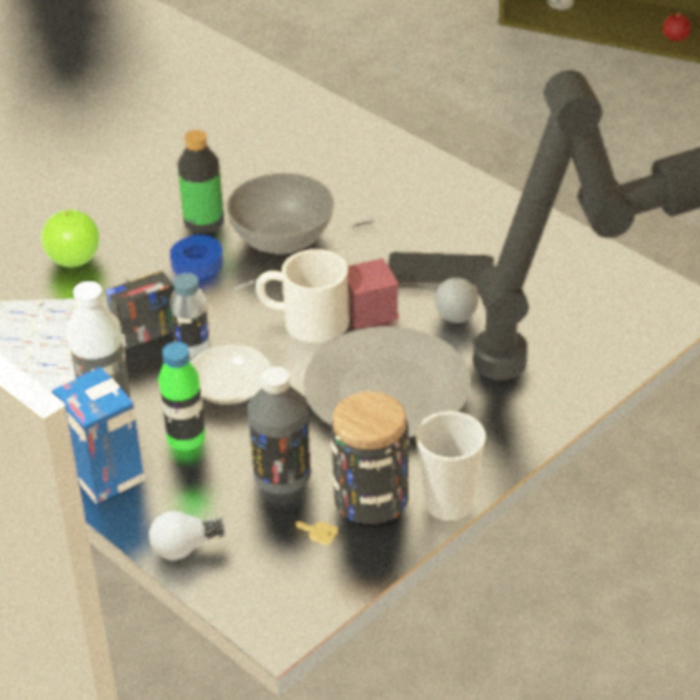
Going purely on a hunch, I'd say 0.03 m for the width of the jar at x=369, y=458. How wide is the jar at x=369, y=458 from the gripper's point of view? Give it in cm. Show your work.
Distance: about 189.3 cm
Endpoints: (333, 458), (408, 458)
Apparent size = 408 - 333 = 75 px
Focal length: about 1720 px
Real size = distance * apparent size / focal length = 189.3 * 75 / 1720 = 8.3 cm
